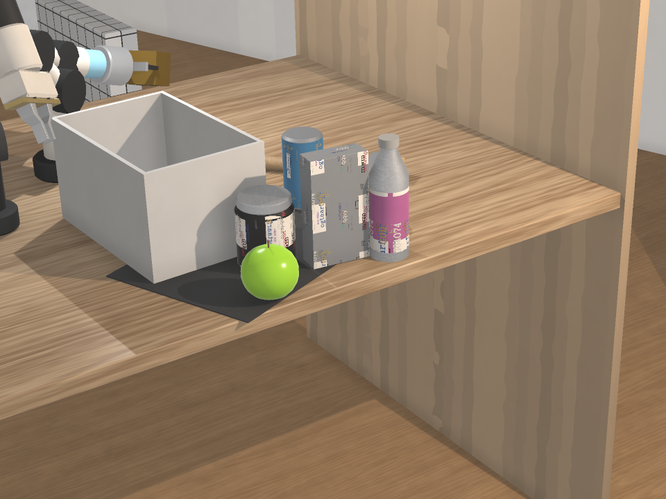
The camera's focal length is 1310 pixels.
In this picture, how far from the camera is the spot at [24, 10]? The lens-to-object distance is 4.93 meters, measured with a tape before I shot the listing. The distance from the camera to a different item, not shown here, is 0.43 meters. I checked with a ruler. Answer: Depth: 4.93 meters.
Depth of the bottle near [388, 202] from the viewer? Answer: Depth: 1.85 meters.
